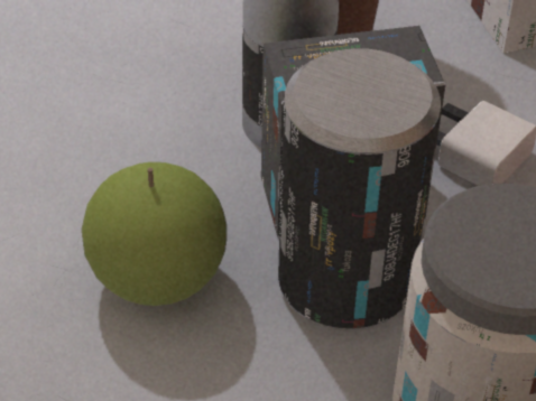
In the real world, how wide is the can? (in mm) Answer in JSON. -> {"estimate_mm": 64}
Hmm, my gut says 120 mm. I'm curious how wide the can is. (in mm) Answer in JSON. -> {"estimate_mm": 64}
